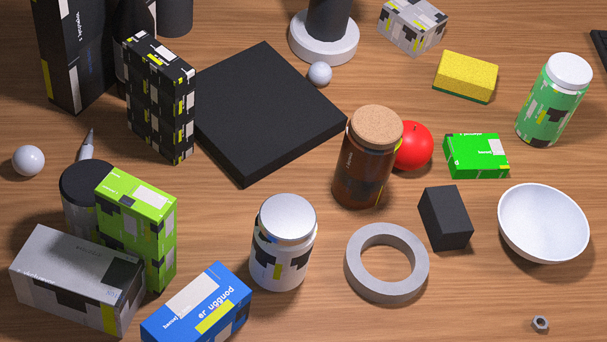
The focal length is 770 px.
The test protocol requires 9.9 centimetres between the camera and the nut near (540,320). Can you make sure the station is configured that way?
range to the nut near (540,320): 102.8 centimetres
